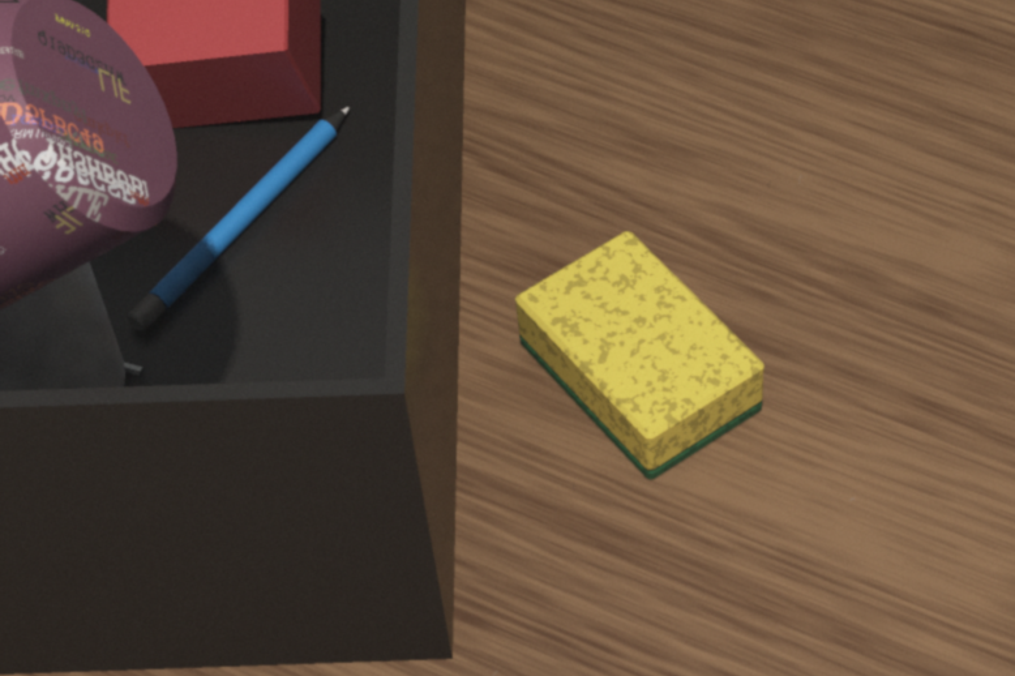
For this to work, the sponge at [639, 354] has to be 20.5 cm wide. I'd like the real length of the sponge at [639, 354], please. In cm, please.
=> 9.6 cm
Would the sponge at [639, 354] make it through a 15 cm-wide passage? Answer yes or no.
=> yes
